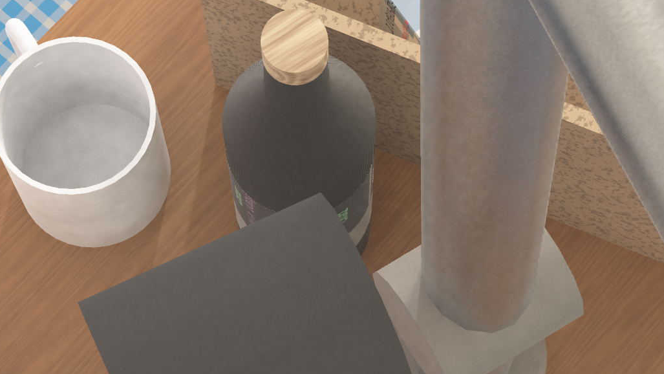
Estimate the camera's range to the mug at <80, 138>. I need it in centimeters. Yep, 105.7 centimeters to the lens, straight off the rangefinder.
105.7 centimeters

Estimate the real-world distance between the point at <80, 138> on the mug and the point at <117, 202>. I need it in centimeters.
7.9 centimeters

